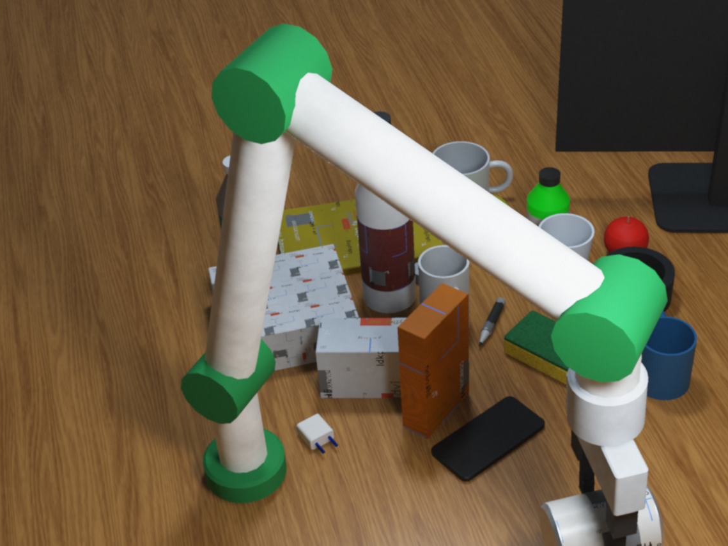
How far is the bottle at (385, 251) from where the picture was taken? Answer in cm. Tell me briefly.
Approximately 165.1 centimeters.

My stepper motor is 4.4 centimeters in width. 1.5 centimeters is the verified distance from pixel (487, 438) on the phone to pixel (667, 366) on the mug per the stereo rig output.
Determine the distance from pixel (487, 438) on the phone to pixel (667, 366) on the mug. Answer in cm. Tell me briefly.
That 1.5 centimeters doesn't fit this picture. I'd estimate 24.3 centimeters.

